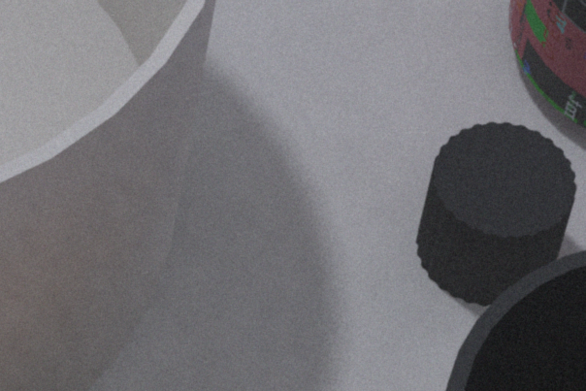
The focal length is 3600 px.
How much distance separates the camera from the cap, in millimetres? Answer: 706
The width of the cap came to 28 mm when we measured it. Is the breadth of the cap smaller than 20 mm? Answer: nope
